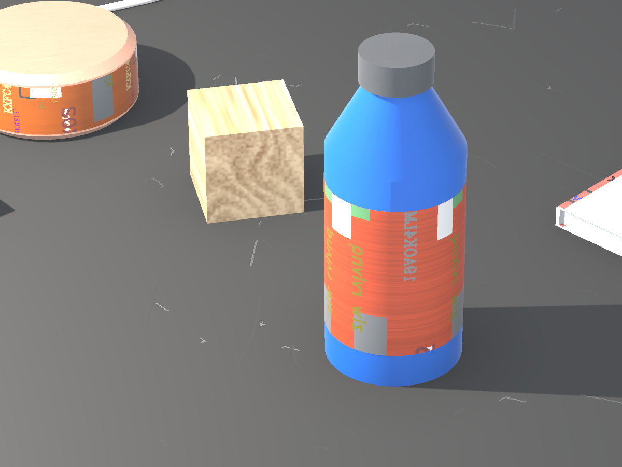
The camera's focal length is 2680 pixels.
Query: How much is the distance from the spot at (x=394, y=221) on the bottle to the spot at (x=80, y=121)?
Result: 25.9 cm.
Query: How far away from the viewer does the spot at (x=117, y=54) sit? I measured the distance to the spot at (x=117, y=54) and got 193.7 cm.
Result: 193.7 cm.
